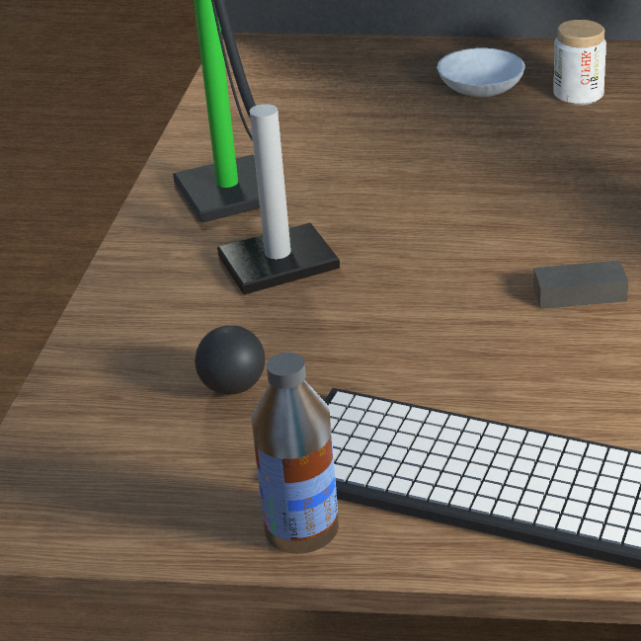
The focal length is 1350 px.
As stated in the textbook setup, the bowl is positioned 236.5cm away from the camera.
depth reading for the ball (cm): 157
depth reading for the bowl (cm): 236.5
